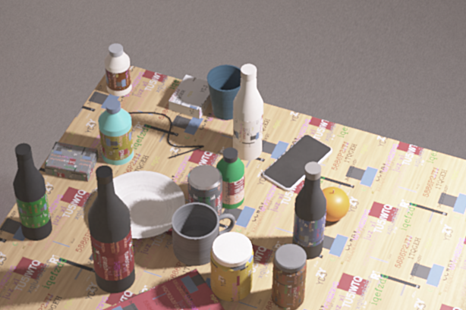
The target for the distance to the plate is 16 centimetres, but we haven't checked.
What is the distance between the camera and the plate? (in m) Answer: 2.49
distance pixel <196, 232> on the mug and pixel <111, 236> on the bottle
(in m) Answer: 0.26
